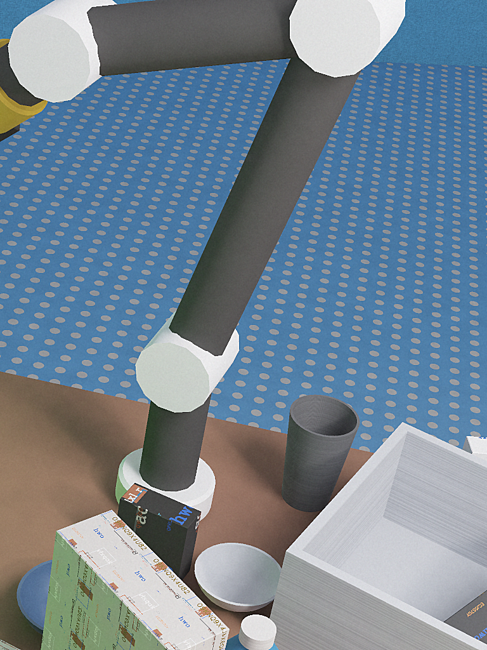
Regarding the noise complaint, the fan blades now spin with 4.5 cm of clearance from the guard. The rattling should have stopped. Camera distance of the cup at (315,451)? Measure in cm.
147.6 cm

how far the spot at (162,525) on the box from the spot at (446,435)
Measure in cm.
196.6 cm

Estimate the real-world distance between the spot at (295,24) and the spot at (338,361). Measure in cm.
230.5 cm

